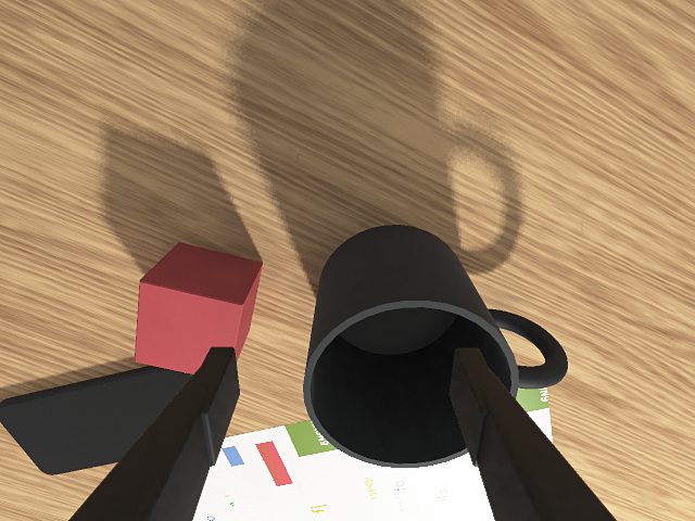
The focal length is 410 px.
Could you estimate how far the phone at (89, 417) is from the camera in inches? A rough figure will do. 11 inches
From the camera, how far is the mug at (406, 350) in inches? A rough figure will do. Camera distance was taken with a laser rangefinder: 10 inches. 10 inches
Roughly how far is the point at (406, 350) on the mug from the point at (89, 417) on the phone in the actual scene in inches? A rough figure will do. 9 inches
